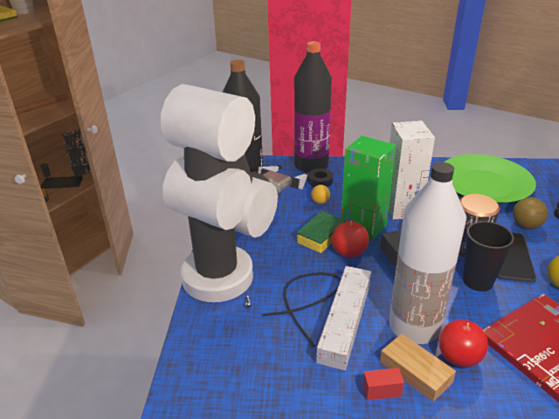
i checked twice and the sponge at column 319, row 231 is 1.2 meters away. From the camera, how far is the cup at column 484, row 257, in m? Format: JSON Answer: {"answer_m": 1.018}
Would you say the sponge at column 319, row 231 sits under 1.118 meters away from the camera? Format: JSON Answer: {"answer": false}
